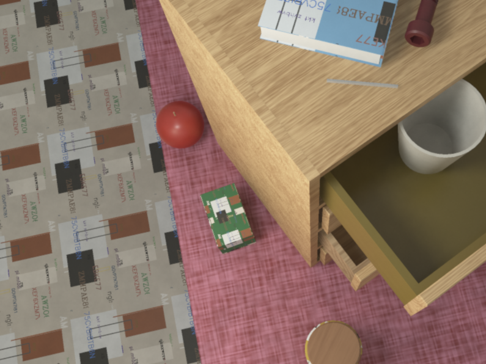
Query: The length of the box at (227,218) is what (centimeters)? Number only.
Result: 9.9
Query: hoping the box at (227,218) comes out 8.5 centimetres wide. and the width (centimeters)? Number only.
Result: 5.6
